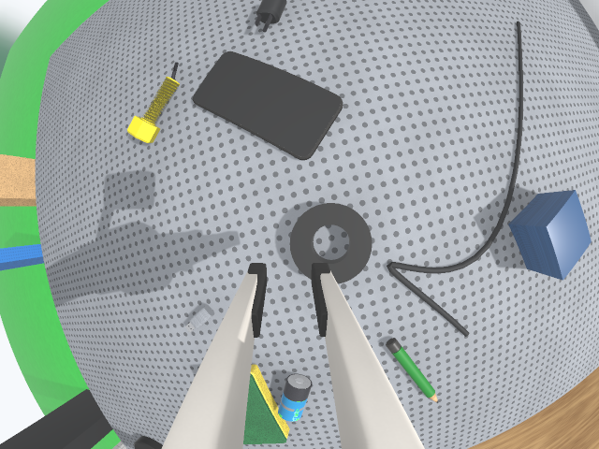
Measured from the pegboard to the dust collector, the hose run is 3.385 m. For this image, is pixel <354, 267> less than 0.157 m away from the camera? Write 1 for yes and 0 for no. 0
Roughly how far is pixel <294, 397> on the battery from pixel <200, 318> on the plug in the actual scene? 0.122 m
